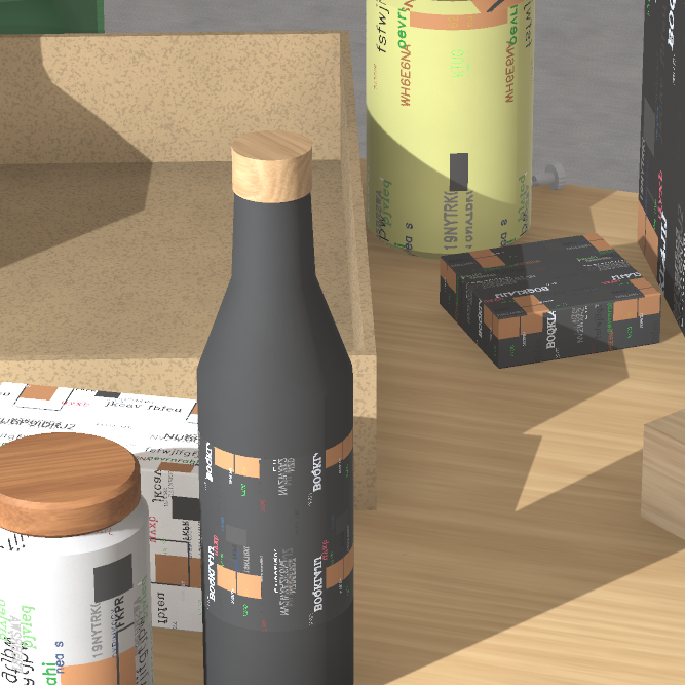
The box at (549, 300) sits 1.7 m from the camera.
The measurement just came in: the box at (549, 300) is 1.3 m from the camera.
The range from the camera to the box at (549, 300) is 1.3 m.
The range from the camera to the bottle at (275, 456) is 1.04 m.
